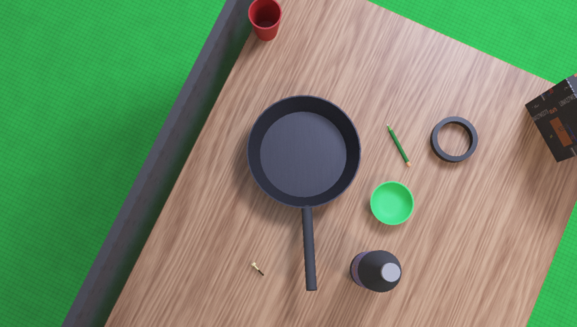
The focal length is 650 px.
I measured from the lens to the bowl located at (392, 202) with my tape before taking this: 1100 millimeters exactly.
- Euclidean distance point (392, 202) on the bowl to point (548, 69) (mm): 935
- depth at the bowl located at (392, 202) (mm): 1100
